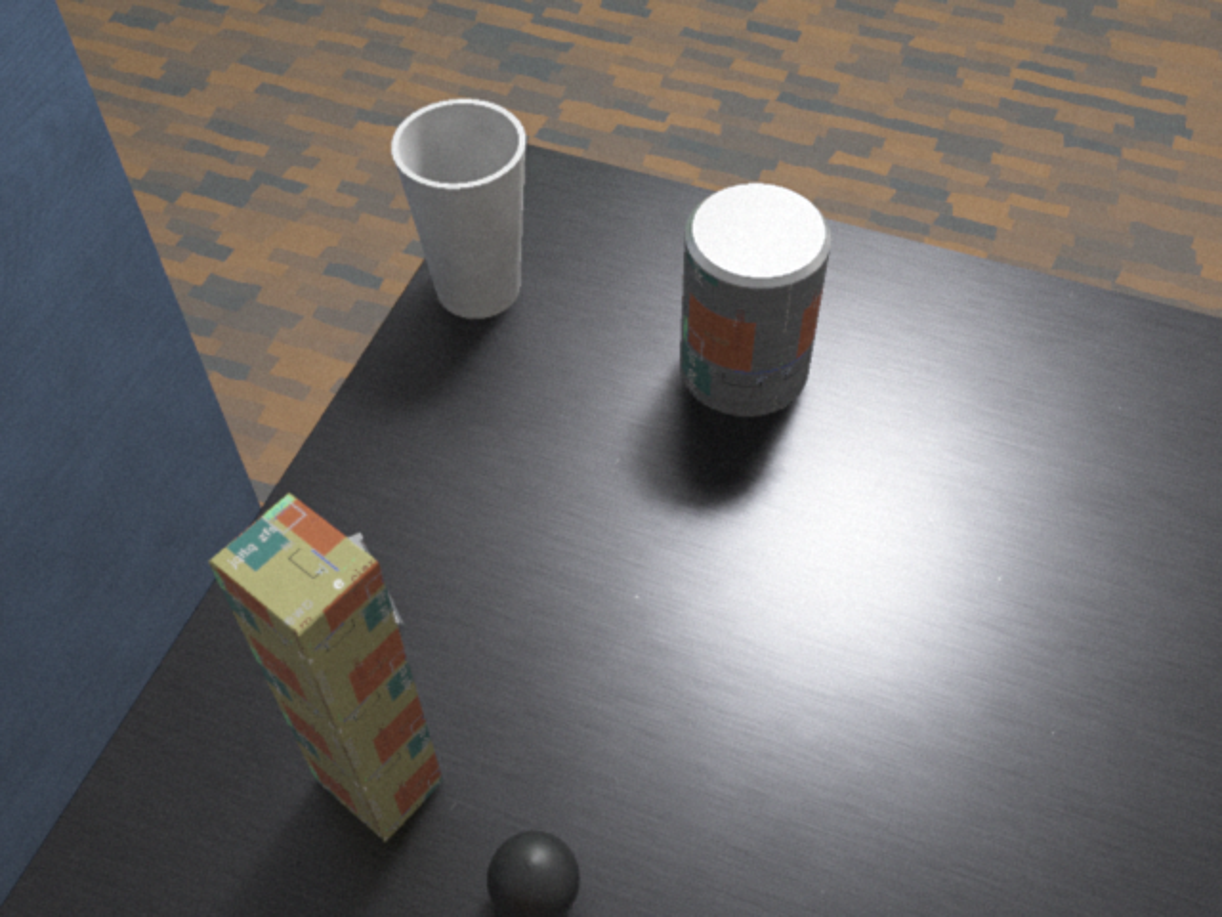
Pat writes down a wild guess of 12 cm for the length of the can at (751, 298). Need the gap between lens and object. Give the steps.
True span ≈ 12.4 cm
Endpoints: (749, 416), (759, 186)
Apparent span = √((759 − 749)² + (416 − 186)²) = 230 px
Focal length ≈ 1320 px
Depth = focal length × true span ÷ apparent span = 1320 × 12.4 ÷ 230 = 71.2 cm
